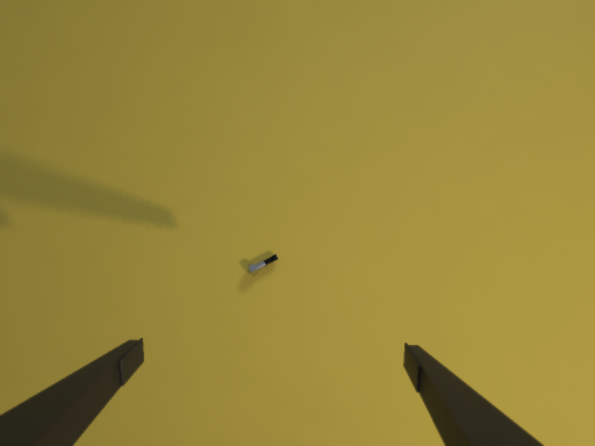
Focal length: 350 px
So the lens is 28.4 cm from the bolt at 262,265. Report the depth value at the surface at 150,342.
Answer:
27.2 cm.
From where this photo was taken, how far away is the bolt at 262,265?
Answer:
28.4 cm.
